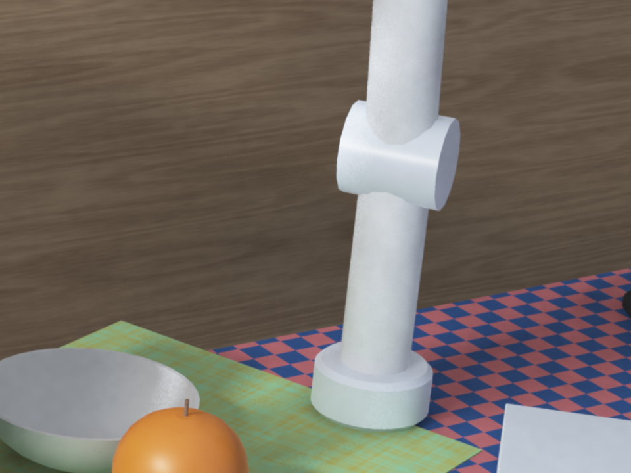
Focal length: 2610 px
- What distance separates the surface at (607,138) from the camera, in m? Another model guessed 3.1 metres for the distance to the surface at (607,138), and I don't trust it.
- about 2.48 metres
